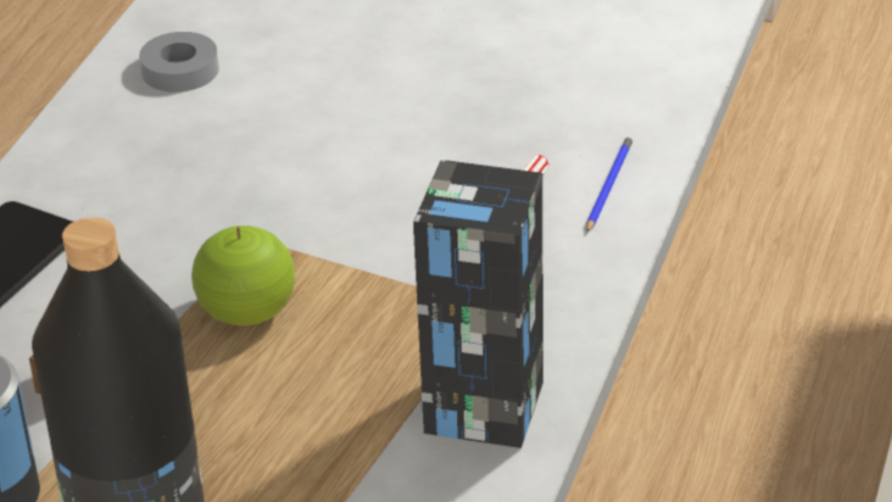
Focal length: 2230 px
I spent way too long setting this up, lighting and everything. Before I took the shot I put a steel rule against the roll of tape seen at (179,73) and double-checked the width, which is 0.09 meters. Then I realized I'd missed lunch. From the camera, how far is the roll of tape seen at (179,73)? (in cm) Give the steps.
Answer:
Physical size = 9.0 cm (from the question)
Opposite edges: (140, 67), (217, 56)
Size in the image = √((217 - 140)² + (67 - 56)²) = 78 px
Distance = focal length × physical size / size in the image = 2230 × 9.0 / 78 = 257.3 cm
